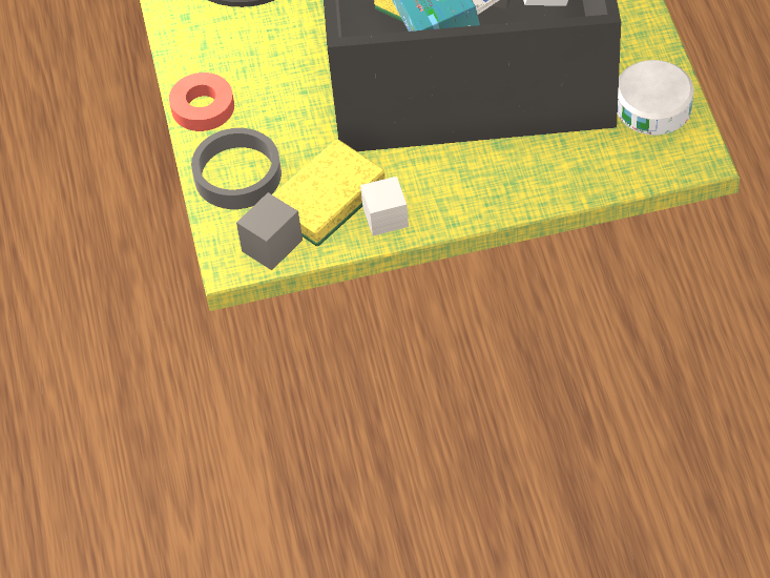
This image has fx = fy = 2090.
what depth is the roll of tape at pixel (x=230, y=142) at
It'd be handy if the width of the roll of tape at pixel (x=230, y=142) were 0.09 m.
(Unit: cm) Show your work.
Physical size ≈ 9.6 cm
Endpoints: (191, 168), (281, 168)
Size in the image = 281 − 191 = 90 px
Depth = focal length × physical size ÷ size in the image = 2090 × 9.6 ÷ 90 = 222.9 cm
